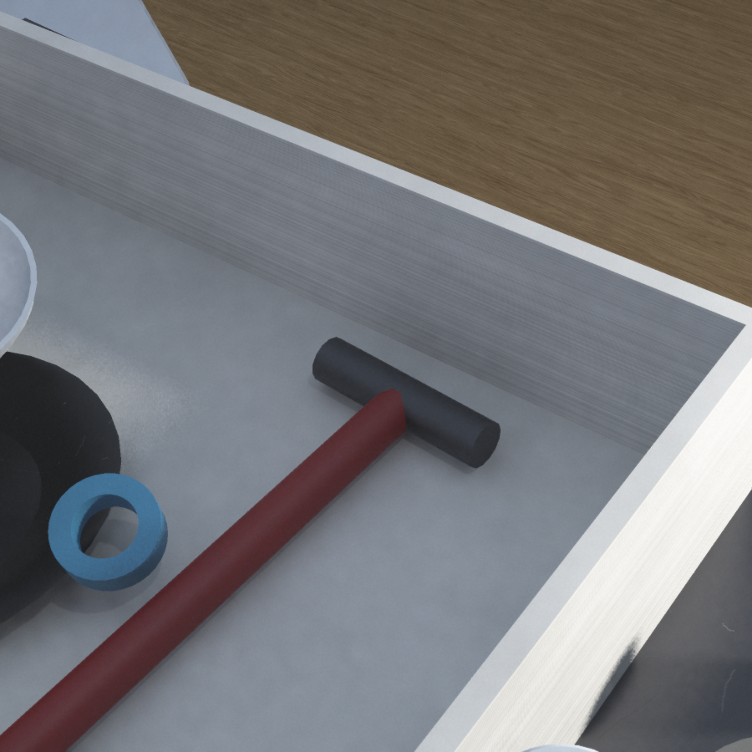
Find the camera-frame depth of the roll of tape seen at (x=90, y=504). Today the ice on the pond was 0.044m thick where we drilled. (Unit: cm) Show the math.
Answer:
Real size ≈ 5.2 cm
Opposite edges: (63, 566), (154, 498)
Size in the image = sqrt((154 - 63)^2 + (566 - 498)^2) = 114 px
Focal length ≈ 1370 px
Distance from the camera = focal length * real size / size in the image = 1370 * 5.2 / 114 = 62.5 cm
